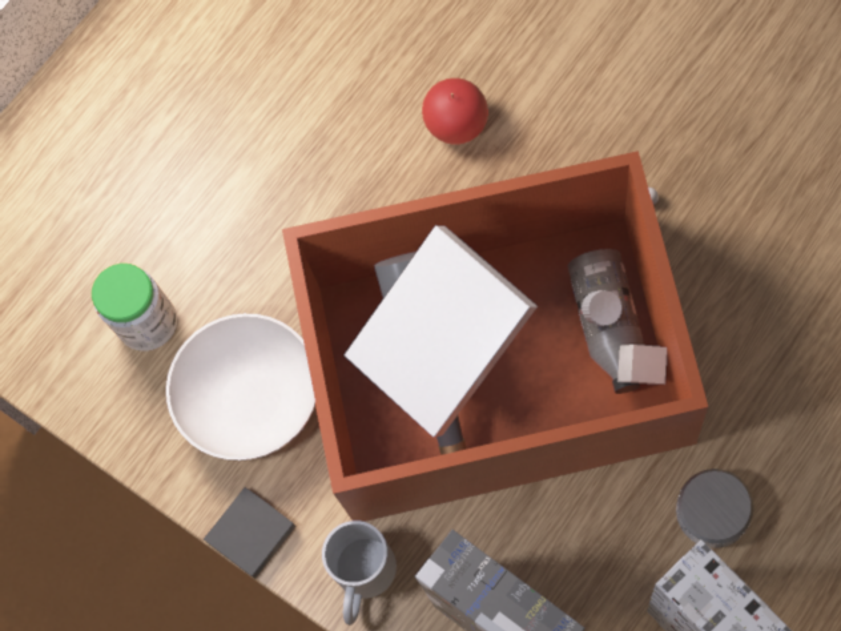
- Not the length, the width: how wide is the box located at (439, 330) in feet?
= 0.5
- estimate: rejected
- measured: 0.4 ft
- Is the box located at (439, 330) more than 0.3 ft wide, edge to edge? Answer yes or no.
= yes
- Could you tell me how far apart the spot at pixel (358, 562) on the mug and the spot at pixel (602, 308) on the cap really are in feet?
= 1.1
